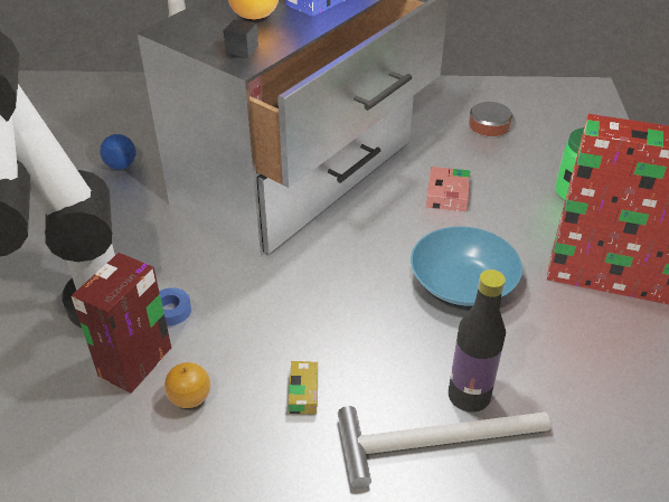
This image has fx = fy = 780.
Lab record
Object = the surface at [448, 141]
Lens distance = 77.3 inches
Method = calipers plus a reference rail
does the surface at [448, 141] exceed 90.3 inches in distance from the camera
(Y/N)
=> N.
